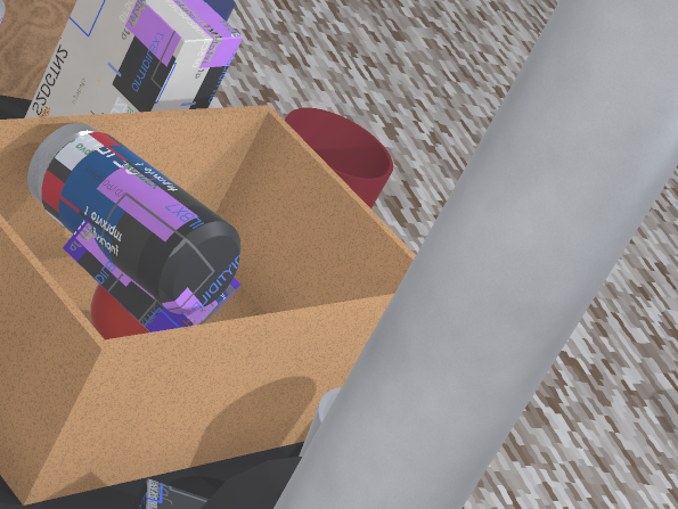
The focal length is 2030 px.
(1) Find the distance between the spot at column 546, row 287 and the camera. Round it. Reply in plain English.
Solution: Measured from the camera, the spot at column 546, row 287 is 85 cm away.
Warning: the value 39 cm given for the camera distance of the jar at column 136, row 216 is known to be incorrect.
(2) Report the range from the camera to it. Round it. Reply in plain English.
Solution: The jar at column 136, row 216 is at a depth of 118 cm.
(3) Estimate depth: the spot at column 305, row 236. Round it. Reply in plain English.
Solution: The spot at column 305, row 236 is at a depth of 139 cm.
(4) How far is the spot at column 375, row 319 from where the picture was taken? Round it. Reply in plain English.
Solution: The distance from the camera to the spot at column 375, row 319 is 127 cm.
